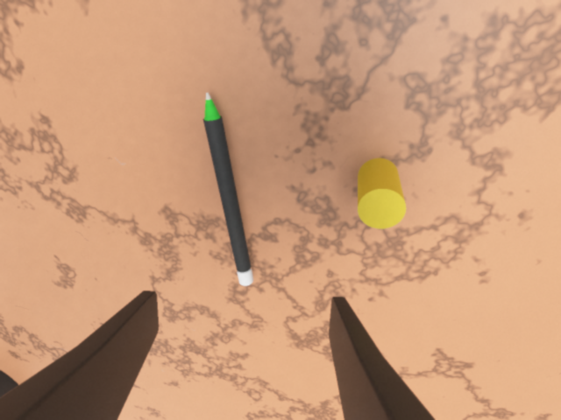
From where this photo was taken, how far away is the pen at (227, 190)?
Roughly 16.8cm
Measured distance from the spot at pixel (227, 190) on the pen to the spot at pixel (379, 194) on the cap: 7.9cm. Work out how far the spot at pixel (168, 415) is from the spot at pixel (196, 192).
Roughly 26.4cm
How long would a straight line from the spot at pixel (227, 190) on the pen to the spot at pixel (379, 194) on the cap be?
7.9cm
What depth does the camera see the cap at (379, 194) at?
Roughly 13.8cm
